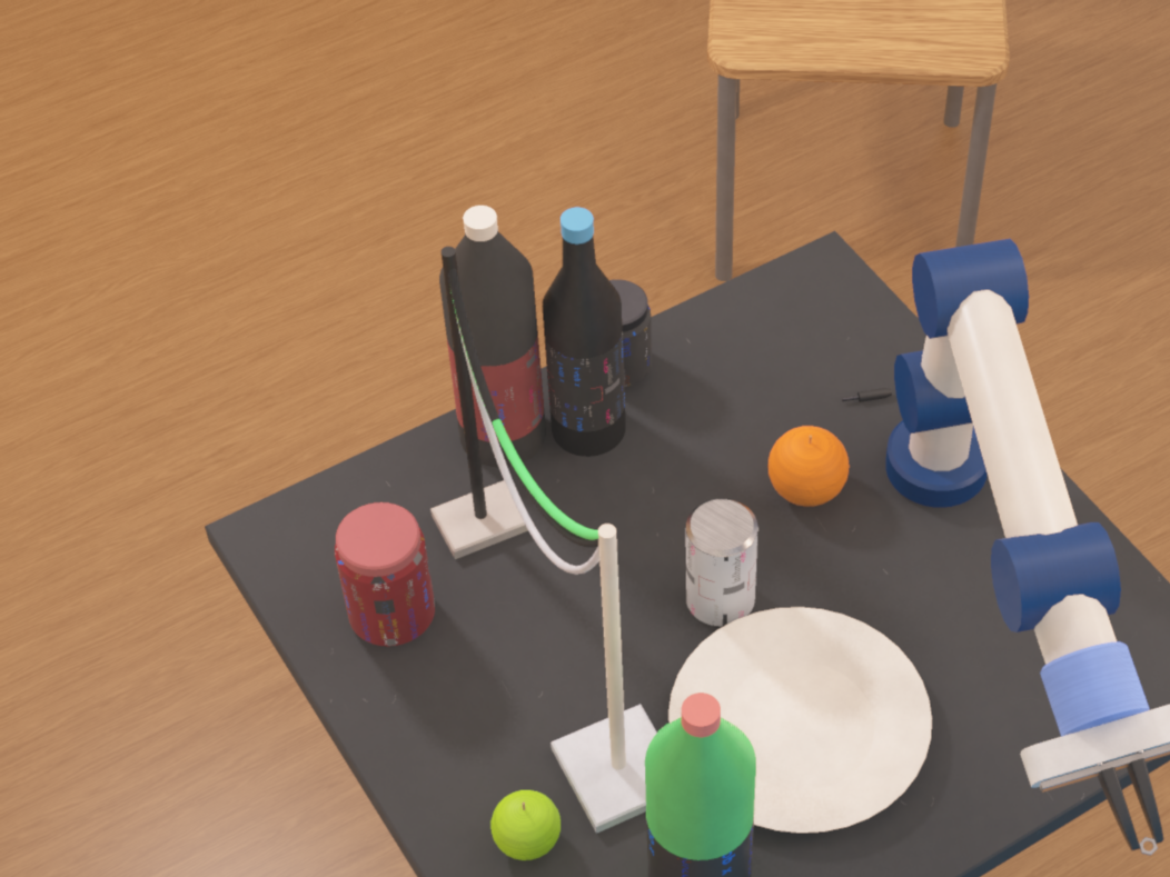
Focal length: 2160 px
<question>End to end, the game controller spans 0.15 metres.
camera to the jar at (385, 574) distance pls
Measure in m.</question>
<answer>1.95 metres from the camera.</answer>
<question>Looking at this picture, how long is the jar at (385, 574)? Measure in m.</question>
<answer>close to 0.14 metres</answer>
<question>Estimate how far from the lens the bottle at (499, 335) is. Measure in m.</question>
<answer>Approximately 2.03 metres.</answer>
